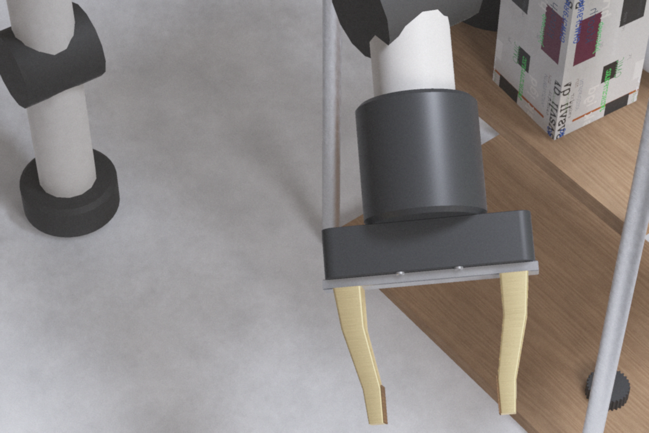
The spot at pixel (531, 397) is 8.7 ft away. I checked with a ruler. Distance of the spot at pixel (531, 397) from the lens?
8.7 ft

